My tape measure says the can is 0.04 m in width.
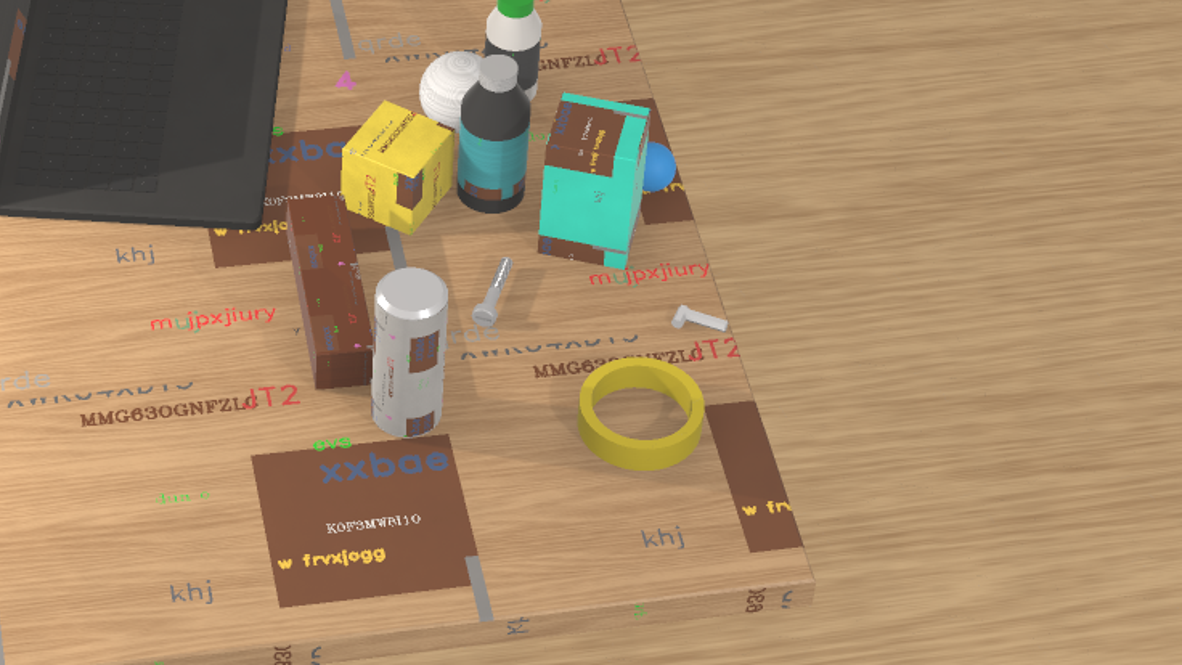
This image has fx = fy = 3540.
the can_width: 0.04 m
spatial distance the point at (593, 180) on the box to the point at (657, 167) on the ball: 0.09 m
